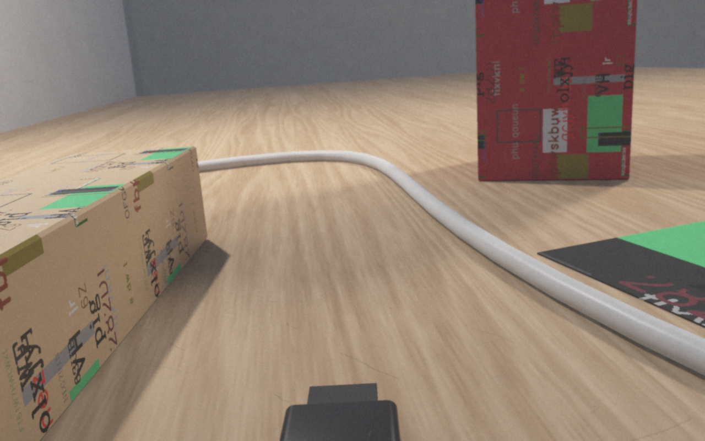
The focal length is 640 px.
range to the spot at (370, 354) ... 14.5 centimetres
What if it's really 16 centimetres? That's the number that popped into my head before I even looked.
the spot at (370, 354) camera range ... 14.5 centimetres
